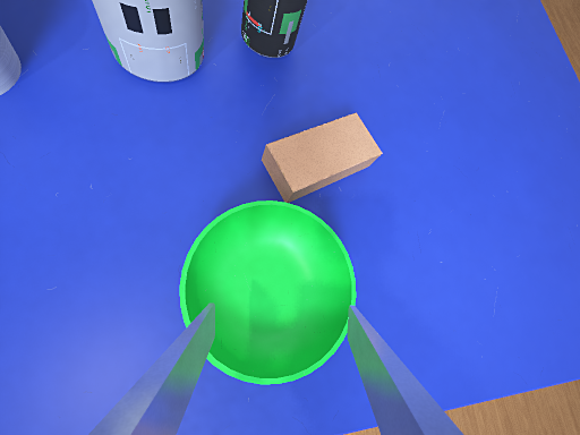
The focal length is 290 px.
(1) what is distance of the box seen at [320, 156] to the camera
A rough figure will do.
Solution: About 9 inches
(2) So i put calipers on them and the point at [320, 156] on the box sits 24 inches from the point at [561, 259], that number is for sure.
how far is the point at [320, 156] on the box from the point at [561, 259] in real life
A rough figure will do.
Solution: 24 inches
